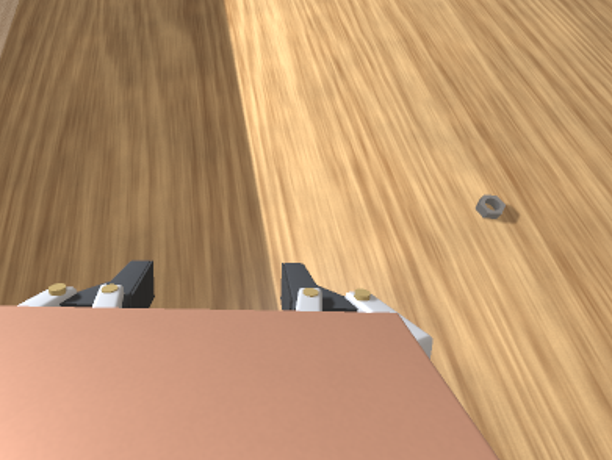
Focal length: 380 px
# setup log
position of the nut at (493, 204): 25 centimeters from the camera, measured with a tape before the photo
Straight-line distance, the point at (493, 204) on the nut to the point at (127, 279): 22 centimeters.
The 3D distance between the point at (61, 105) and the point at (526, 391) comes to 35 centimeters.
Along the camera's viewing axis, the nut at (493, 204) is 25 centimeters out.
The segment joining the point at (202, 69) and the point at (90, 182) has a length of 13 centimeters.
